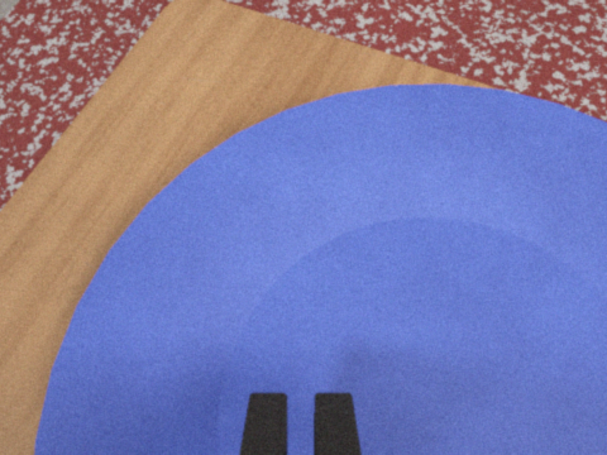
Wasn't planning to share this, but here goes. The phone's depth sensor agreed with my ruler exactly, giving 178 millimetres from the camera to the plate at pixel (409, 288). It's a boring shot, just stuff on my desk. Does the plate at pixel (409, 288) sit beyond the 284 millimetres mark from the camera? No.
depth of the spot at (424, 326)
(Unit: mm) Approx. 172 millimetres.
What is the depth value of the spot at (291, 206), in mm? Approx. 189 millimetres.
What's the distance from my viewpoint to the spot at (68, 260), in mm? Approx. 197 millimetres.
